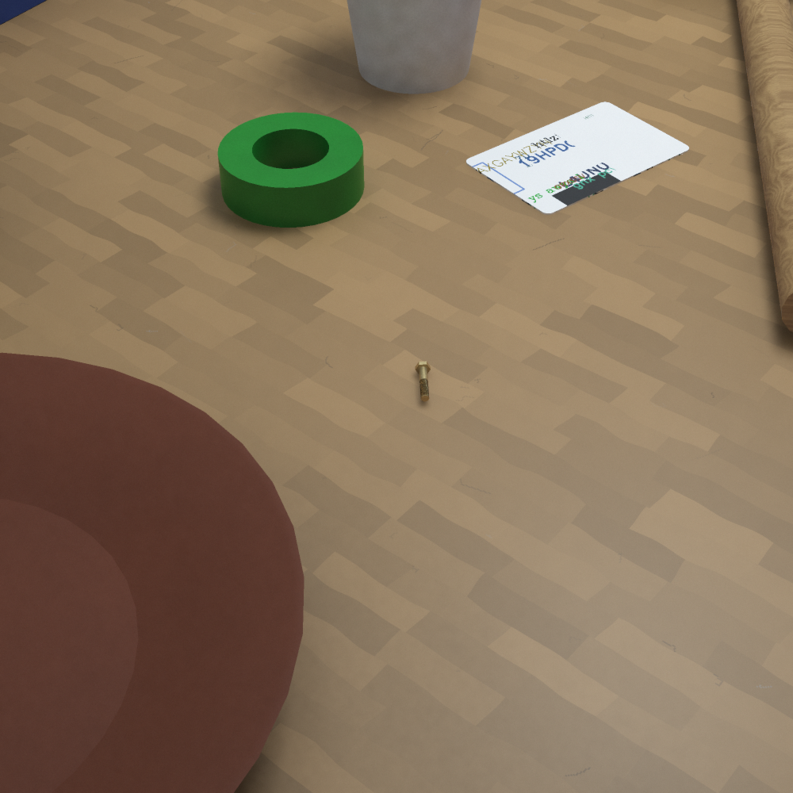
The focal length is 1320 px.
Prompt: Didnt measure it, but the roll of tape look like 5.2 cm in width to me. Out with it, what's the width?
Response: 5.8 cm

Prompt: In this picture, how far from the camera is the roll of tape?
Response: 52.5 cm

